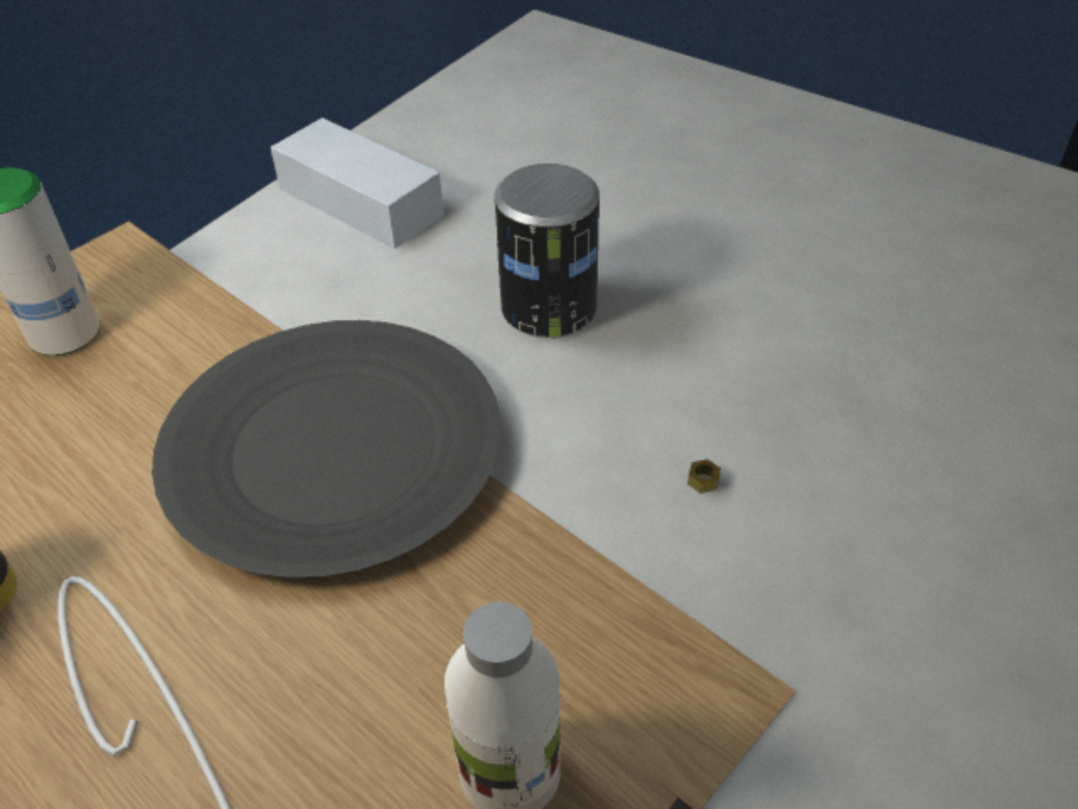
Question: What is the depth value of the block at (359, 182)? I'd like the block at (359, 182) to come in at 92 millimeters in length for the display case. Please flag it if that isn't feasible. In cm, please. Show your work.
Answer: True size ≈ 15.4 cm
Opposite edges: (281, 140), (435, 220)
Size in pixels = √((435 - 281)² + (220 - 140)²) = 174 px
Focal length ≈ 1050 px
Depth = focal length × true size / size in pixels = 1050 × 15.4 / 174 = 92.9 cm
